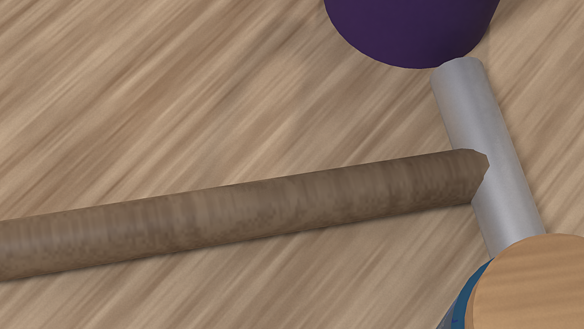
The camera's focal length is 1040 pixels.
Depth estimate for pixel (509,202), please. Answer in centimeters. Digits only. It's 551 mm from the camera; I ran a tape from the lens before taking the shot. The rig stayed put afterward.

55.1

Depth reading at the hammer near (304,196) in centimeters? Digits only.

54.1

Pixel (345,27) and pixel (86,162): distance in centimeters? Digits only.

17.3

